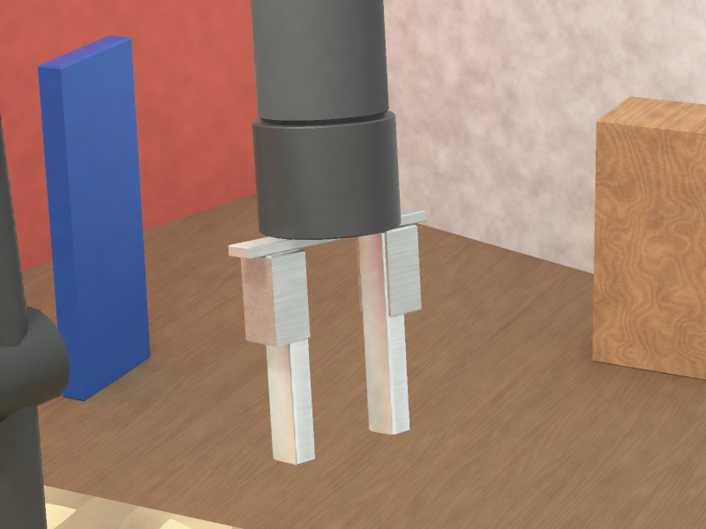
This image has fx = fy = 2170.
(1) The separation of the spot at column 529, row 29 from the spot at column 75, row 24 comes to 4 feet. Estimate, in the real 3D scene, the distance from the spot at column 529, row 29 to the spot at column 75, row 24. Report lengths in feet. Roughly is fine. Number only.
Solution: 4
